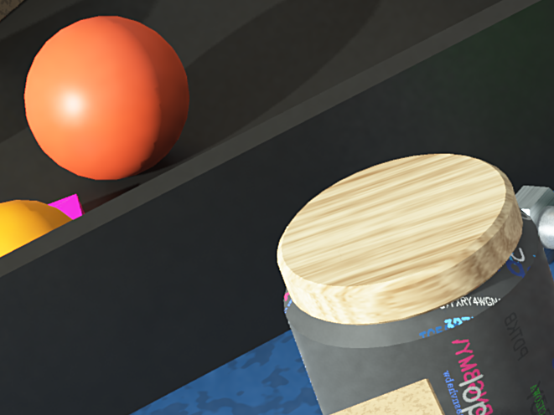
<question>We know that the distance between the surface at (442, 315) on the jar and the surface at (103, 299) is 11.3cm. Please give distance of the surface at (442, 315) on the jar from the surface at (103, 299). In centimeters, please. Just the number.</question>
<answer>11.3</answer>
